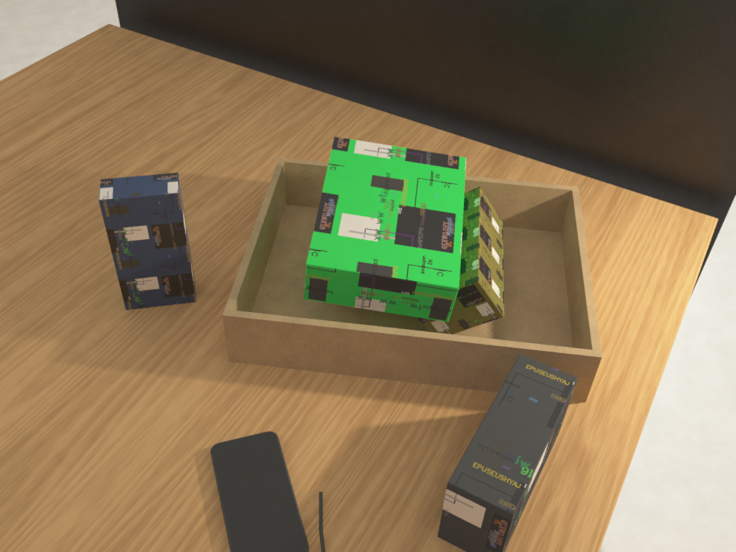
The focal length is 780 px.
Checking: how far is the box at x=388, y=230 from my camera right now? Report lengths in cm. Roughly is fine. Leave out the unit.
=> 86
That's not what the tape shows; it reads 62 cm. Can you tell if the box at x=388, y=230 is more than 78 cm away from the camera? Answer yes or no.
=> no
